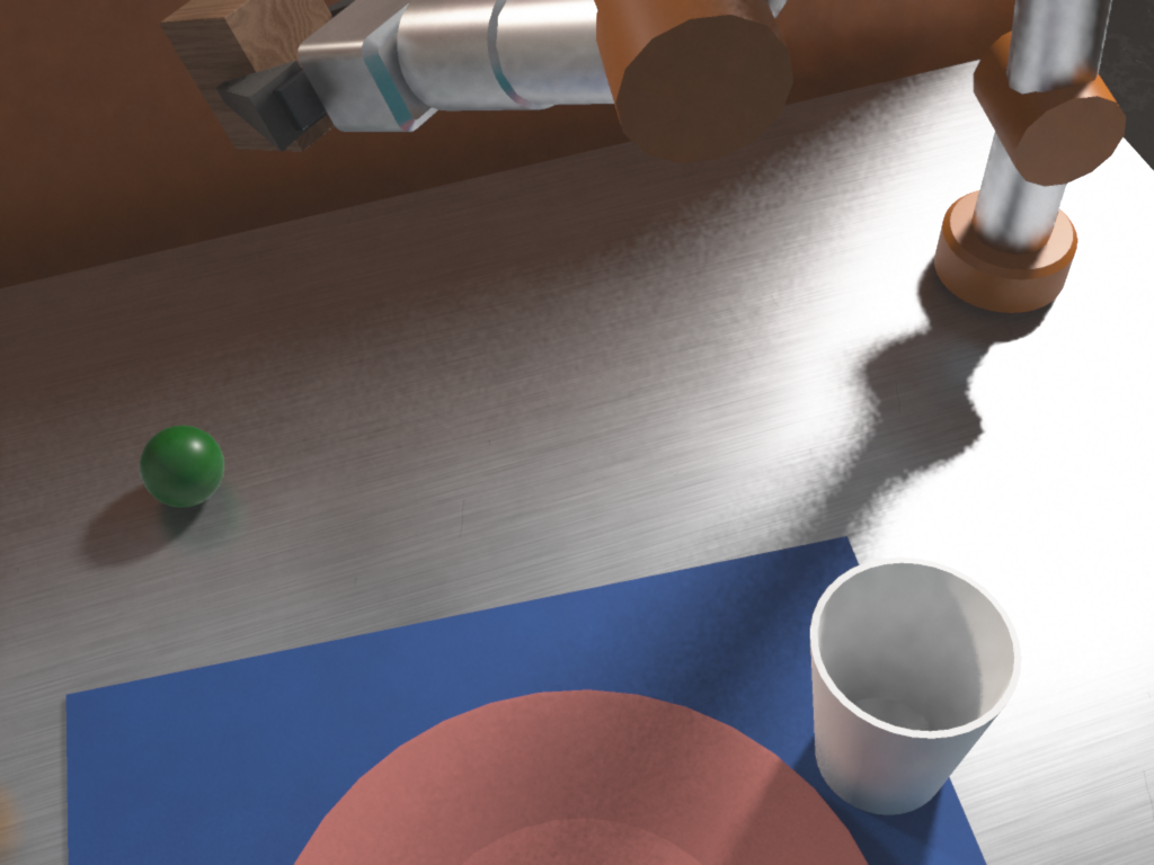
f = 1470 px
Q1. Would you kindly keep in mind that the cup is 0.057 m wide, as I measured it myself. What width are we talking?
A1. 0.057 m

